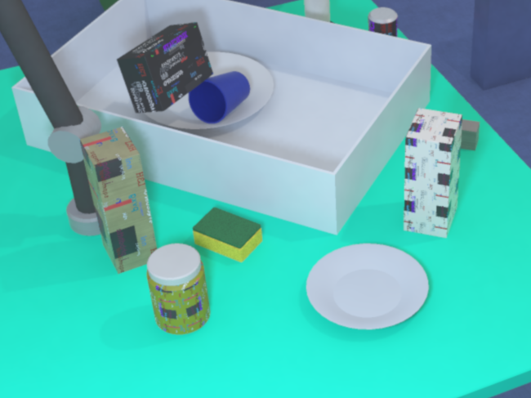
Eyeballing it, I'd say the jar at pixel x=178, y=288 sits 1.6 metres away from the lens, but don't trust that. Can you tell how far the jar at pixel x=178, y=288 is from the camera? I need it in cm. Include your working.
Actual span ≈ 12.8 cm
Edge pixels: (170, 245), (185, 333)
Span in the image = √((185 - 170)² + (333 - 245)²) = 89 px
Focal length ≈ 1070 px
Distance = focal length × actual span / span in the image = 1070 × 12.8 / 89 = 153.9 cm
